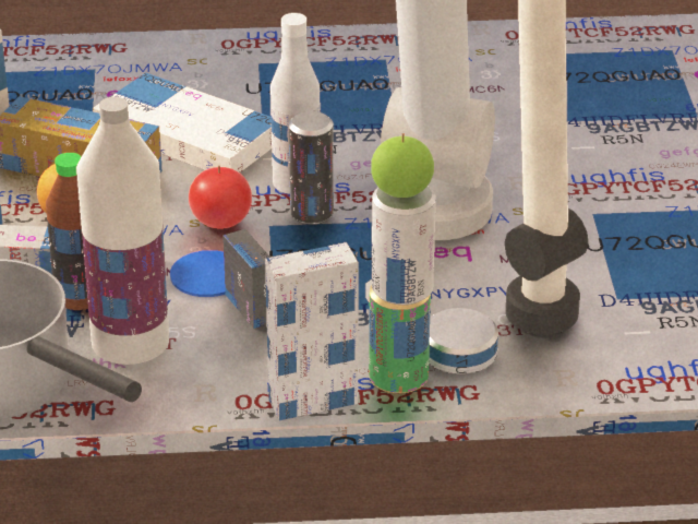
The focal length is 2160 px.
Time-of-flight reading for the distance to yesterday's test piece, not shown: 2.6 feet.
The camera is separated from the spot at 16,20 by 14.5 feet.
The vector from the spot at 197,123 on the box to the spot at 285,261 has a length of 1.9 feet.
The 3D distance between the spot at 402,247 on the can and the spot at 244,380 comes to 0.9 feet.
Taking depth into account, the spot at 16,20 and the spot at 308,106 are 6.3 feet apart.
